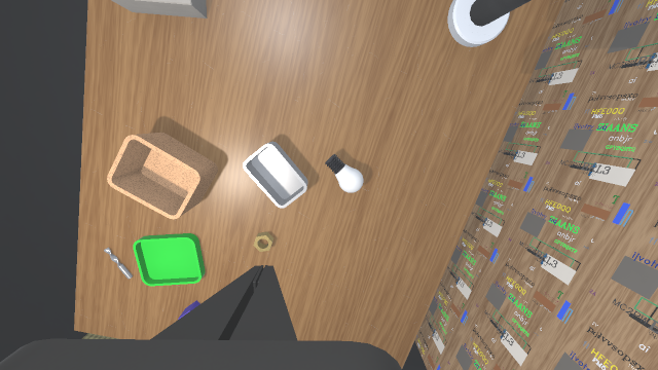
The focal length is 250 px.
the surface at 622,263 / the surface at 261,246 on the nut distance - 22.1 inches
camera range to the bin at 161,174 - 18.1 inches
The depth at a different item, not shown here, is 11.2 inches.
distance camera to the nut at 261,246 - 19.5 inches
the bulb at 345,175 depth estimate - 17.1 inches
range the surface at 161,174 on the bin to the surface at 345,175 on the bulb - 13 inches
